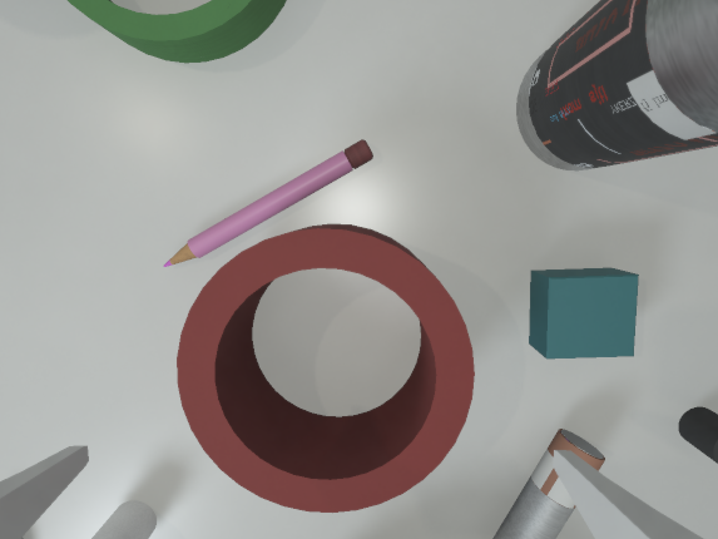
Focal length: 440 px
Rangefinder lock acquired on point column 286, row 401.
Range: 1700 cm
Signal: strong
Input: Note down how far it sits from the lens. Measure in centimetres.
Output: Roughly 20 cm. The 1700 cm figure must have the wrong number or unit.
